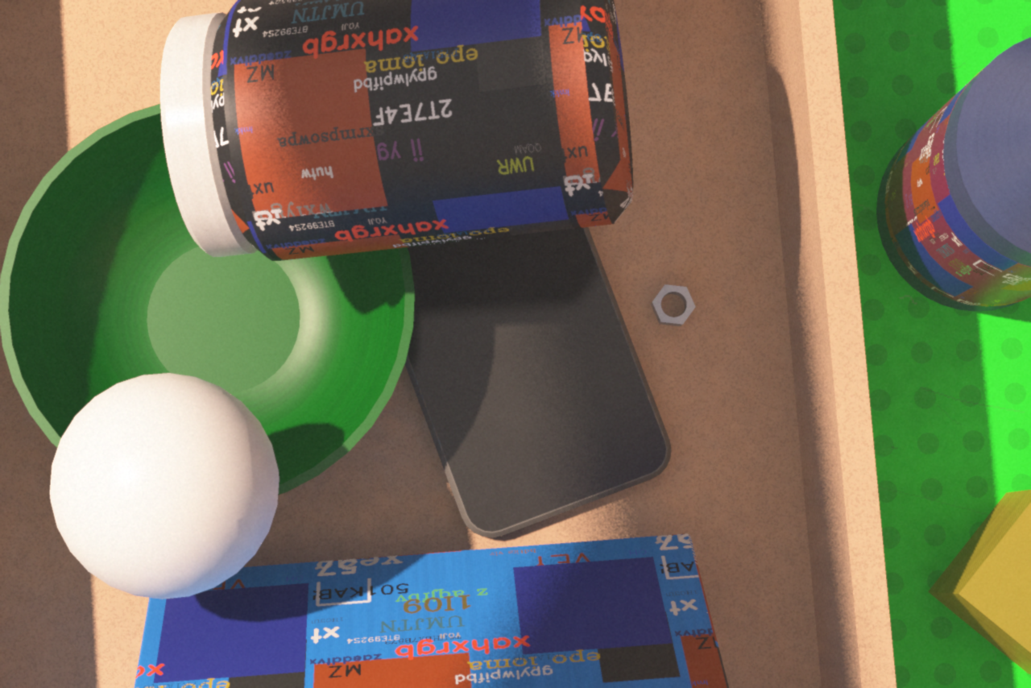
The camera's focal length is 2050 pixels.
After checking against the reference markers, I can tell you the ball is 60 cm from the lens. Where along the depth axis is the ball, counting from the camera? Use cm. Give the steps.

Depth: about 60.0 cm (from the question)
So the depth is 60.0 cm.
